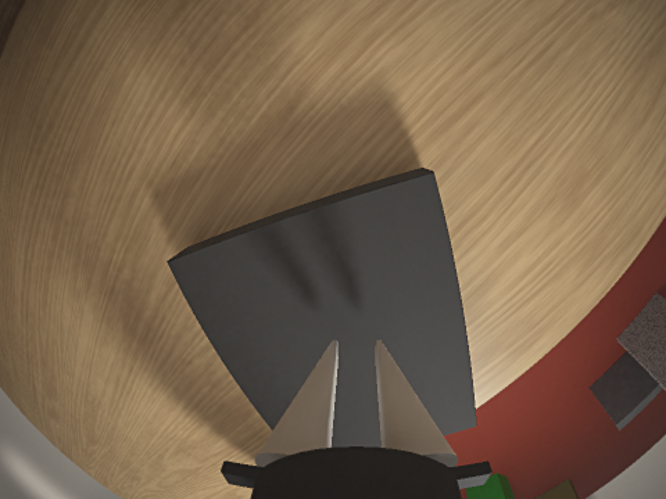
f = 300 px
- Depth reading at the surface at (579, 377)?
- Looks like 1.08 meters.
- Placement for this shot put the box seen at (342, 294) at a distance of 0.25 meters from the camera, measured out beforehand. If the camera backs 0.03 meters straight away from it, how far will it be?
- It works out to 0.28 meters.
